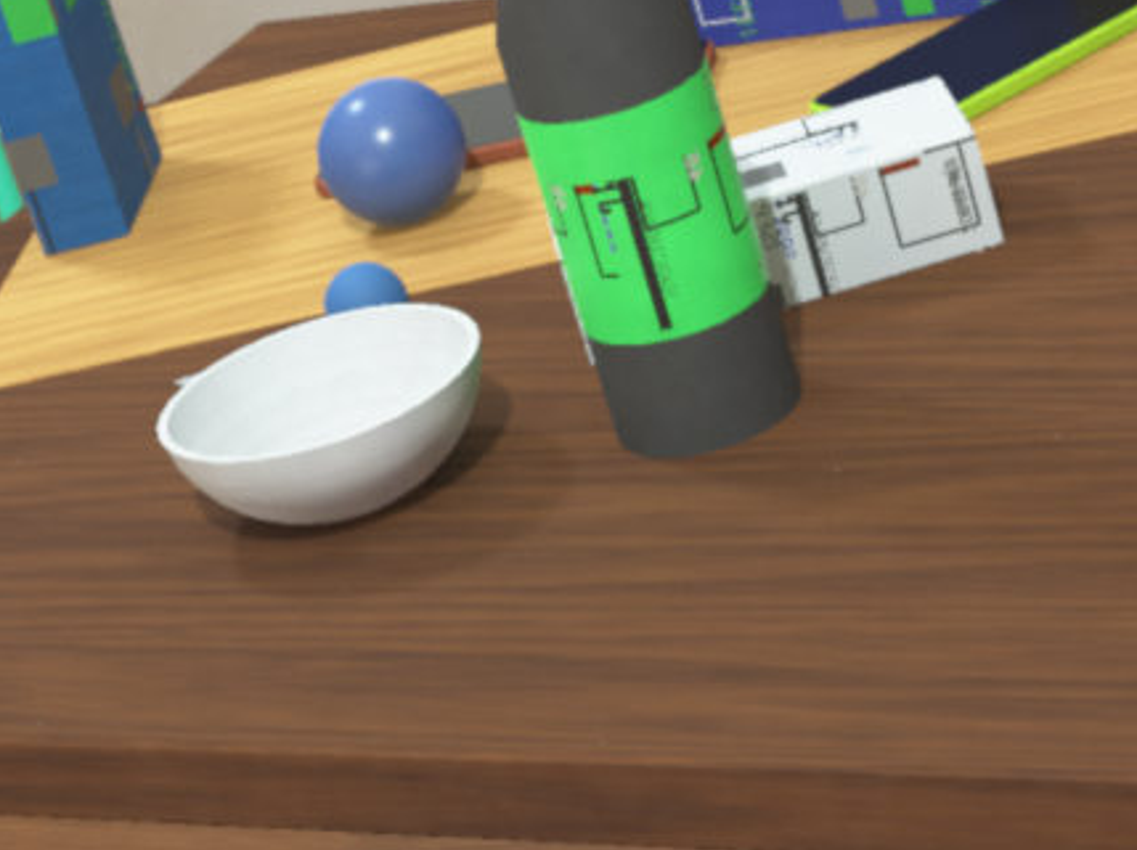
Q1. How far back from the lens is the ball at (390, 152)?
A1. It's roughly 1.42 metres from the lens.

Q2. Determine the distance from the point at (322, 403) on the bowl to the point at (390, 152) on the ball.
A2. That's roughly 0.17 metres.

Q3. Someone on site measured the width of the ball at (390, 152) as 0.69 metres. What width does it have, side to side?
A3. 0.69 metres can't be right. It looks like about 0.05 metres.

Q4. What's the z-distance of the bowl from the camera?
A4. Roughly 1.28 metres.

